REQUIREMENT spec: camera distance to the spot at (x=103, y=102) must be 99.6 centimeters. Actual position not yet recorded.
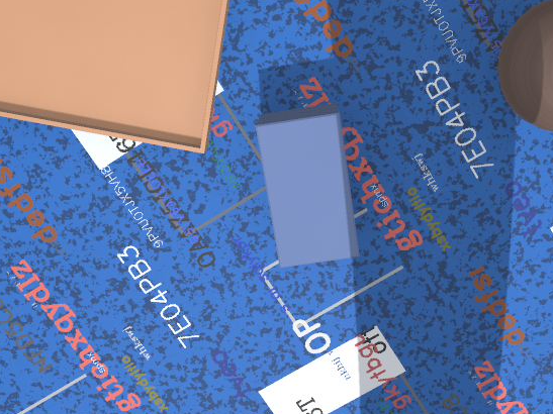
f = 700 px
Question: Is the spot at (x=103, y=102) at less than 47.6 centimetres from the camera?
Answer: Yes.

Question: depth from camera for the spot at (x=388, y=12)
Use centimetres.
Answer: 36.8 centimetres.

